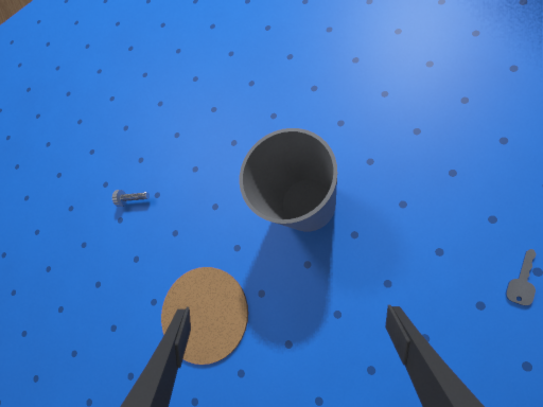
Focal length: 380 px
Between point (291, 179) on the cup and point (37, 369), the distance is 0.34 m.
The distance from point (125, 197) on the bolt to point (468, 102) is 0.37 m.
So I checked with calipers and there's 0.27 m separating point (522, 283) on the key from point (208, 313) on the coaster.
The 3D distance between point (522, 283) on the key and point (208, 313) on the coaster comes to 0.27 m.
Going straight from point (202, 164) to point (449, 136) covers 0.25 m.
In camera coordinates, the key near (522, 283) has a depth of 0.3 m.
